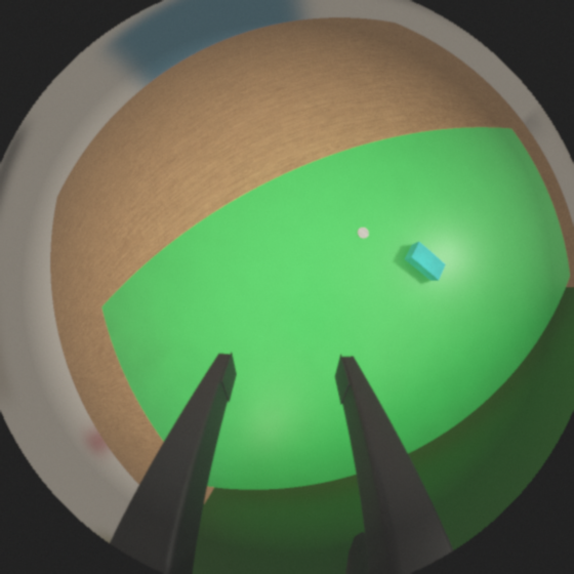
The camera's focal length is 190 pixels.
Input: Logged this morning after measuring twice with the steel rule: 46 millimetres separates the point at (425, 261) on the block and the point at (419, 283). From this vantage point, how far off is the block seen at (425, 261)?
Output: 270 millimetres
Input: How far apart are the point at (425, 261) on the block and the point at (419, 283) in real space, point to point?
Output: 46 millimetres
